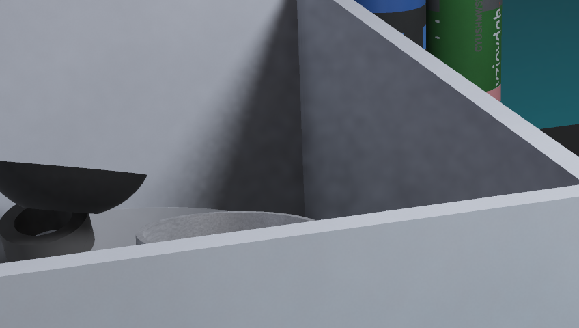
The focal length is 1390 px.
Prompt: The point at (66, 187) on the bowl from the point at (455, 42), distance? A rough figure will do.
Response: Roughly 40 centimetres.

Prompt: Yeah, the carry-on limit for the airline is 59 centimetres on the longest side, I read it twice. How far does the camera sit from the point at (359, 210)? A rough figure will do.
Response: Roughly 75 centimetres from the viewpoint.

